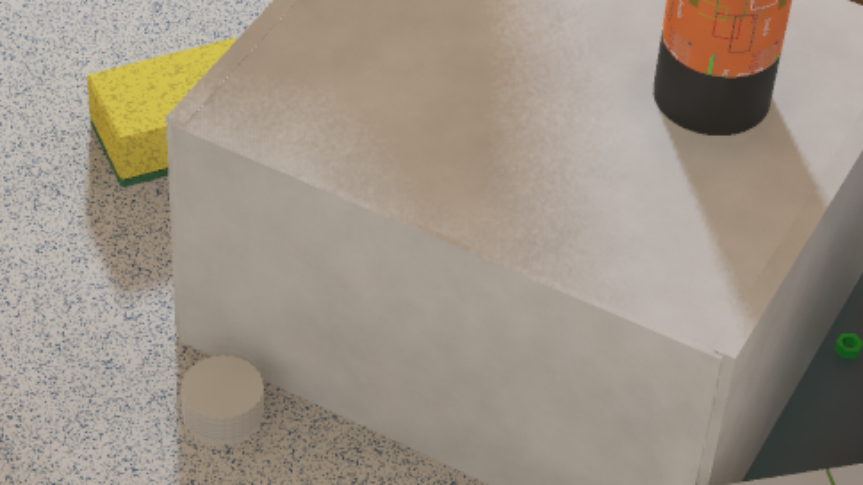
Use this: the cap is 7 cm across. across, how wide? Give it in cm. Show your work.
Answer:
Real size ≈ 7.0 cm (from the question)
Answer: 7.0 cm
